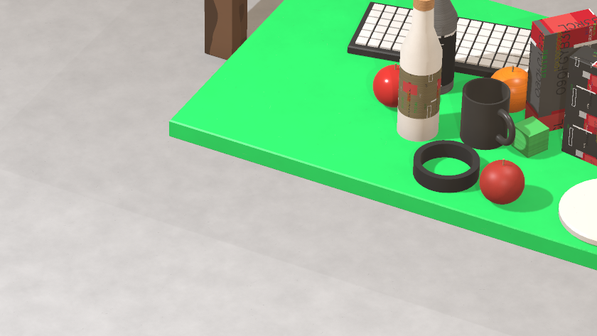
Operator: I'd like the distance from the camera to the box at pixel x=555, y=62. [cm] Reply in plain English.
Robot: The depth of the box at pixel x=555, y=62 is 418 cm.
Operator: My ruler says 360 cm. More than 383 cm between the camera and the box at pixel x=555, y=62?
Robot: No.
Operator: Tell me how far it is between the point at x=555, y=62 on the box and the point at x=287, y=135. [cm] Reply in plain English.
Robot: The 3D distance between the point at x=555, y=62 on the box and the point at x=287, y=135 comes to 34 cm.
